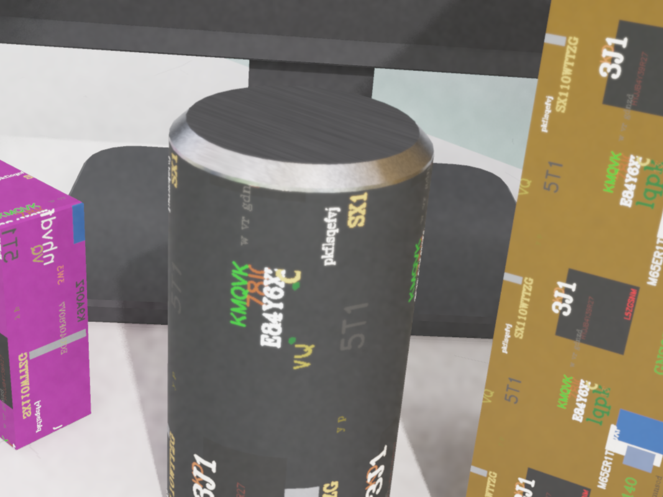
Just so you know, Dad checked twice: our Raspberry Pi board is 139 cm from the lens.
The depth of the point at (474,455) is 27 cm.
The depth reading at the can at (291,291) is 23 cm.
